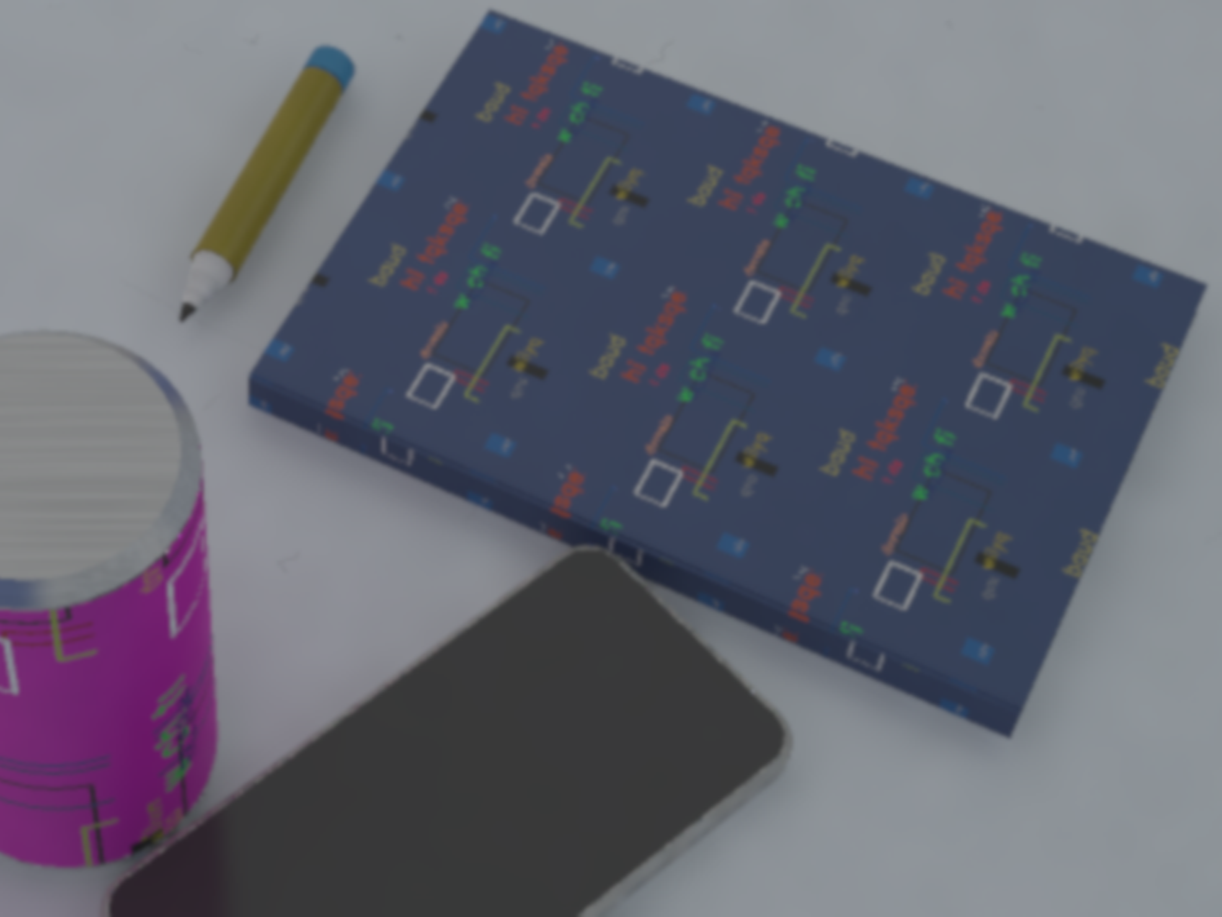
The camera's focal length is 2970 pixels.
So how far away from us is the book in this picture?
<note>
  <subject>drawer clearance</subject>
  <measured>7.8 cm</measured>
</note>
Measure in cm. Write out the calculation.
Real size: about 19.8 cm
Edges: (370, 189), (1106, 511)
Size in the image = sqrt((1106 - 370)^2 + (511 - 189)^2) = 803 px
Distance = focal length * real size / size in the image = 2970 * 19.8 / 803 = 73.2 cm
